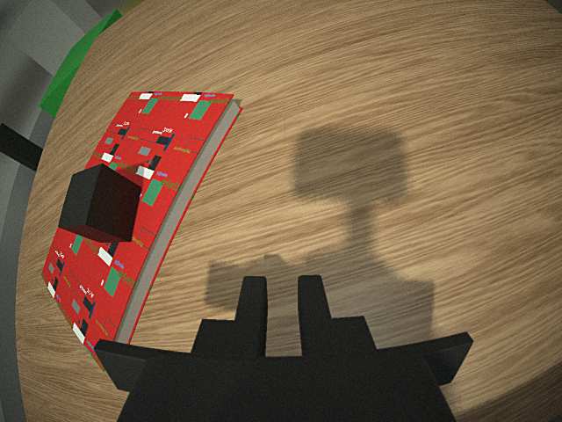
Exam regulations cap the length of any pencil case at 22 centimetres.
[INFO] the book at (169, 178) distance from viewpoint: 17 centimetres
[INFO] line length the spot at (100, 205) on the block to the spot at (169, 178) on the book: 5 centimetres
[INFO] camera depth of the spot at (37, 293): 22 centimetres
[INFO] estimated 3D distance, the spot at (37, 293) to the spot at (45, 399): 13 centimetres
